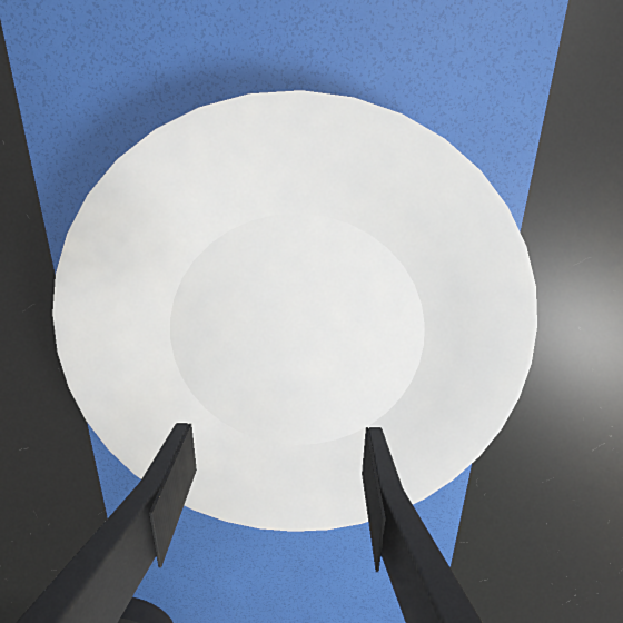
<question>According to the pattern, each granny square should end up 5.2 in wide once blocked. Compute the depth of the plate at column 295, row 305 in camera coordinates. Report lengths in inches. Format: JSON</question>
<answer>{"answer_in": 9.5}</answer>
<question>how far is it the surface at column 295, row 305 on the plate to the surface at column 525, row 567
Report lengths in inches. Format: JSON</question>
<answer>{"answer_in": 11.5}</answer>
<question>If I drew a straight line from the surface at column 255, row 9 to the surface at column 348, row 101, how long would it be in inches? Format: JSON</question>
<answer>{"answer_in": 2.5}</answer>
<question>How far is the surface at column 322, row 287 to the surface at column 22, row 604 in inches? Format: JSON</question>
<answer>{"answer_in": 14.7}</answer>
